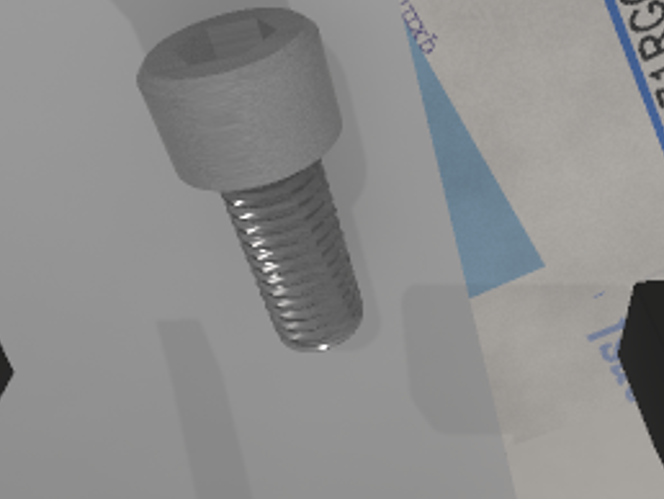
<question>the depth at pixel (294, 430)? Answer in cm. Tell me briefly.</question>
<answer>20.3 cm or so.</answer>
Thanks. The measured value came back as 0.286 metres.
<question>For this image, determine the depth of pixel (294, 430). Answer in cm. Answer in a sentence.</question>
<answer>It's 28.6 cm away.</answer>
